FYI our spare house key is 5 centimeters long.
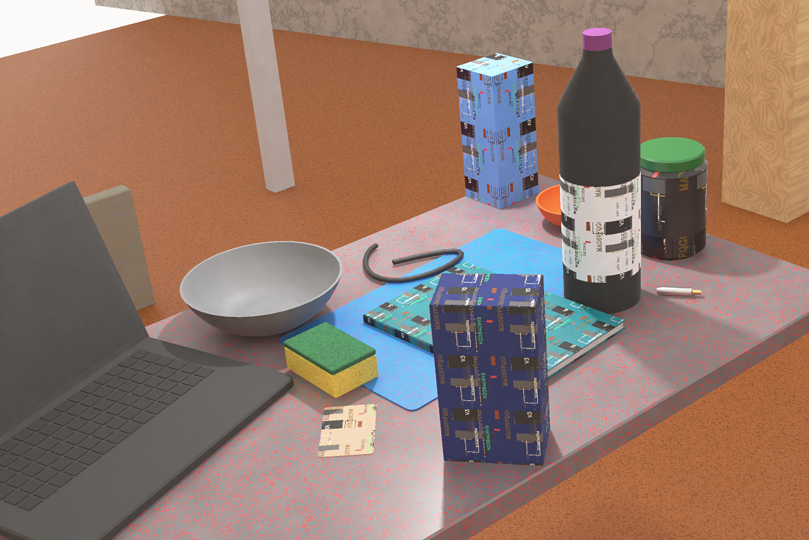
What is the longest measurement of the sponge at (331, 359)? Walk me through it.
Distance from the camera ~ 125.1 cm
Edge pixels: (291, 337), (369, 381)
Apparent size = sqrt((369 - 291)**2 + (381 - 337)**2) = 90 px
Focal length ~ 1180 px
Real size = distance from the camera * apparent size / focal length = 125.1 * 90 / 1180 = 9.5 cm
